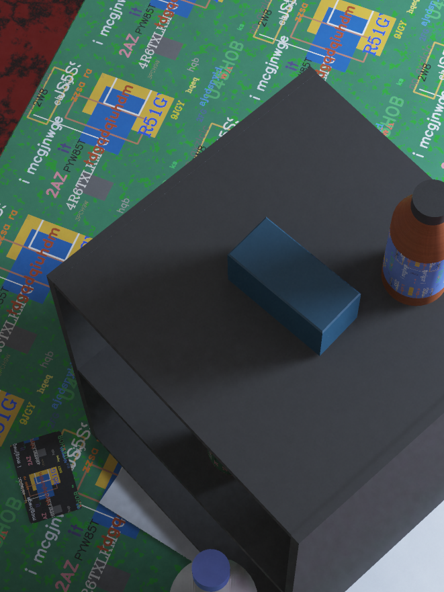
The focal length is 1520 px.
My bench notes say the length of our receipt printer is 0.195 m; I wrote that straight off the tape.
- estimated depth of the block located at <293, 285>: 1.136 m.
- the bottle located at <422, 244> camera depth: 1.091 m.
